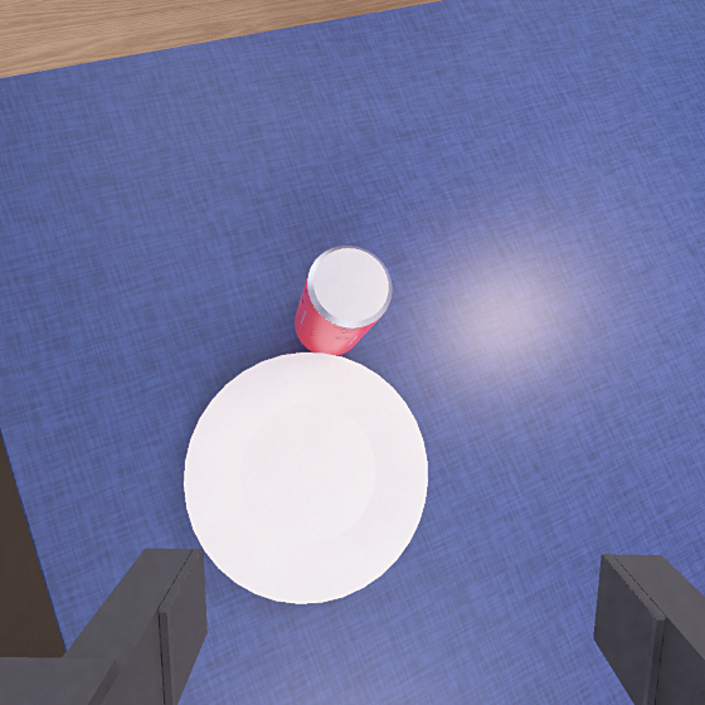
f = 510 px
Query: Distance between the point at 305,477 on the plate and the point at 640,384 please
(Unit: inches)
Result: Roughly 14.9 in
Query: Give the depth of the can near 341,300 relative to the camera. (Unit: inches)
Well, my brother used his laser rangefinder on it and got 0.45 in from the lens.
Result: I think there's been a mix-up: it looks like 14.9 in, not 0.45 in.
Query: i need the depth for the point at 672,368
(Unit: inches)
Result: Roughly 22.4 in
